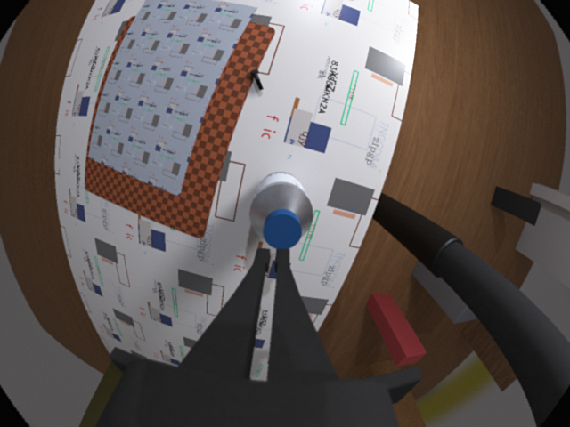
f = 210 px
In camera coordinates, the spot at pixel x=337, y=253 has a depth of 0.31 meters.
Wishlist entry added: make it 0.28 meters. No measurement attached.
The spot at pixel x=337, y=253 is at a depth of 0.31 meters.
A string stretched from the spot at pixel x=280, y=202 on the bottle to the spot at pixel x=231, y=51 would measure 0.22 meters.
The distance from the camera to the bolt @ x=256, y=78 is 0.22 meters.
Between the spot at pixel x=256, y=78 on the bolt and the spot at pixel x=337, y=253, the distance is 0.27 meters.
